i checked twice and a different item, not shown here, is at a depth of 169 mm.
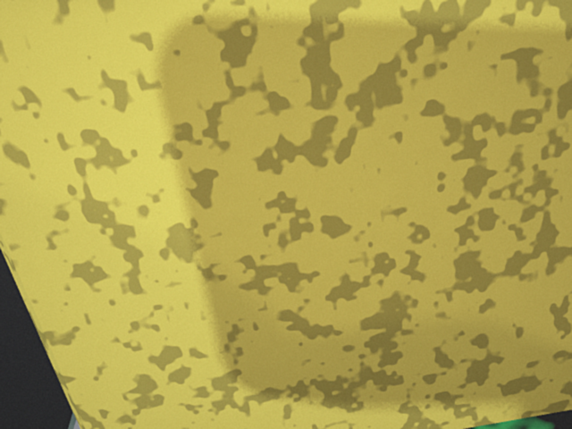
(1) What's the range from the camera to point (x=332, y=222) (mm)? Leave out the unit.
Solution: 39
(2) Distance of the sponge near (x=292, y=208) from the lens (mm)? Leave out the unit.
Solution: 39
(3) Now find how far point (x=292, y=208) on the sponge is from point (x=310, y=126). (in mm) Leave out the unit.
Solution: 8
